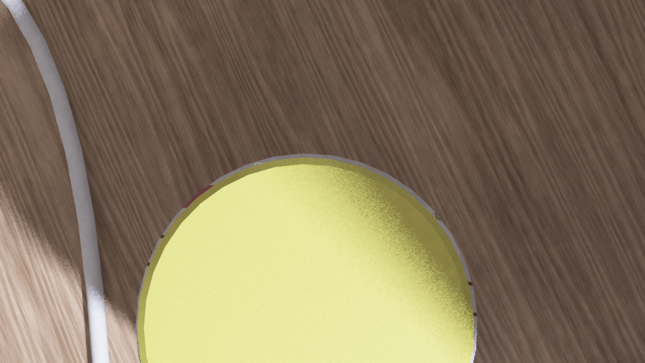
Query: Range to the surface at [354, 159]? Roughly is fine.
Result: approximately 37 centimeters
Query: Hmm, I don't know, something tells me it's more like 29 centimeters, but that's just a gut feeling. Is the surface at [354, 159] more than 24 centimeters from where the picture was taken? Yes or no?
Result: yes
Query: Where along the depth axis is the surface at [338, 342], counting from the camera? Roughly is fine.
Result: approximately 25 centimeters
